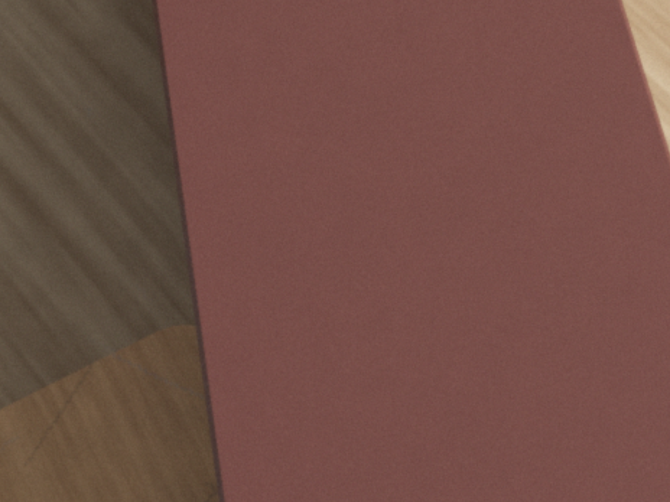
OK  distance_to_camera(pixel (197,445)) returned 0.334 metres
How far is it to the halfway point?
It works out to 0.167 metres.
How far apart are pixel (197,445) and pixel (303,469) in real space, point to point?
Straight line: 0.053 metres.
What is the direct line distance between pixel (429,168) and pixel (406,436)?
0.055 metres
